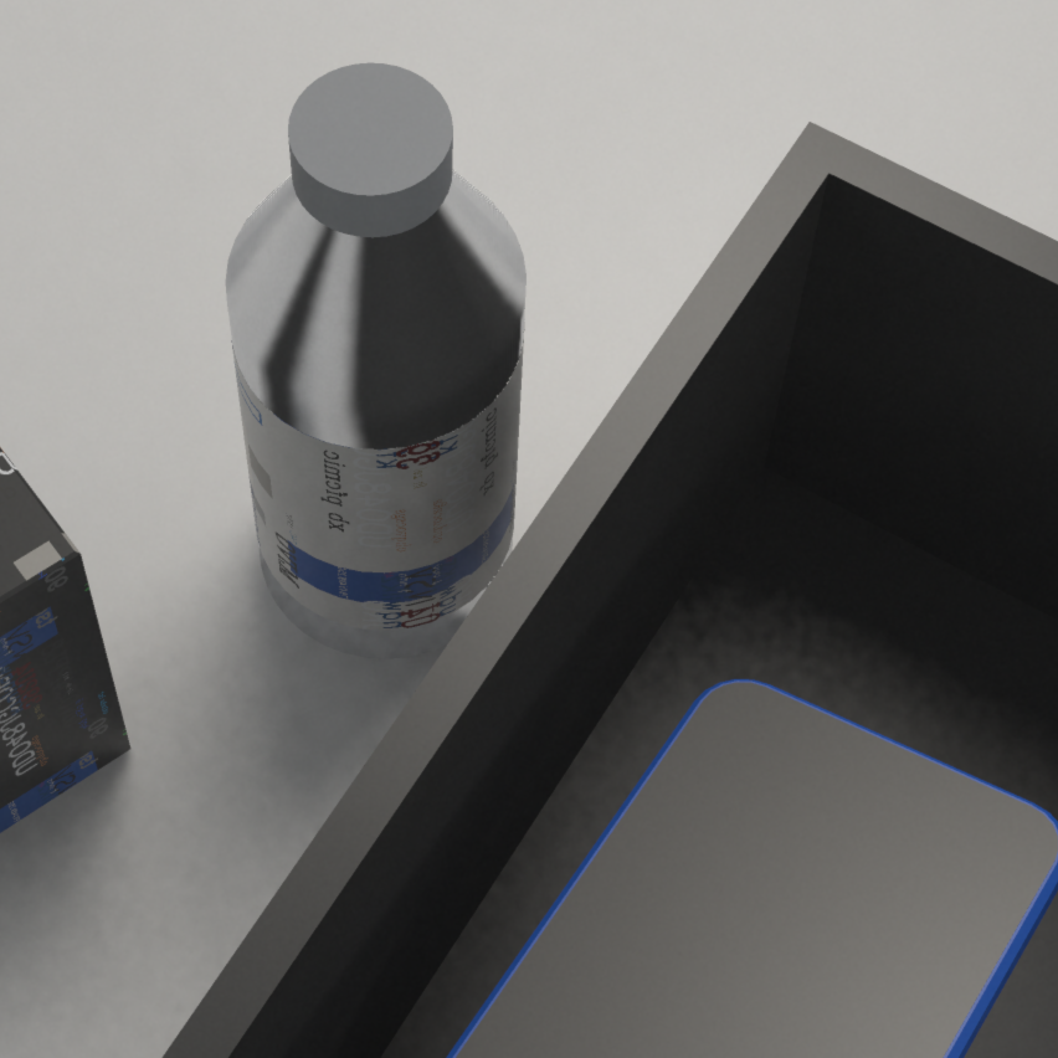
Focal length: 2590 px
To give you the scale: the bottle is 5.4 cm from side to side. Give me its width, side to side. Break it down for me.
Physical span = 5.4 cm, as given
So the width is 5.4 cm.
